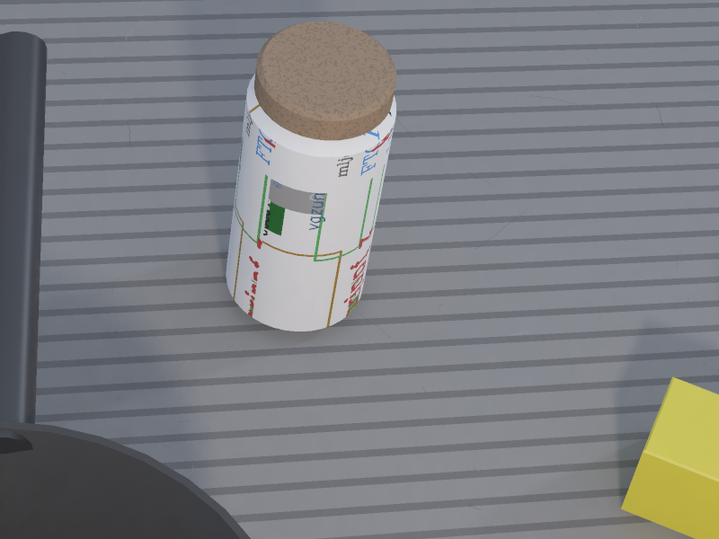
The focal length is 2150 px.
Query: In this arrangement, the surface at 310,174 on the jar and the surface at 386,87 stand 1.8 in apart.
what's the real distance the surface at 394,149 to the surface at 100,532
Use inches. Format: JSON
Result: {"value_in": 11.7}
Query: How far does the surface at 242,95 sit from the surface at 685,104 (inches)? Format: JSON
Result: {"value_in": 8.6}
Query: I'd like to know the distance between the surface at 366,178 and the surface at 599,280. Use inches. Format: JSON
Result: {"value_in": 6.2}
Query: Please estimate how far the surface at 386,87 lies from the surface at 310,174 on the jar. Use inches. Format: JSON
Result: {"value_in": 1.8}
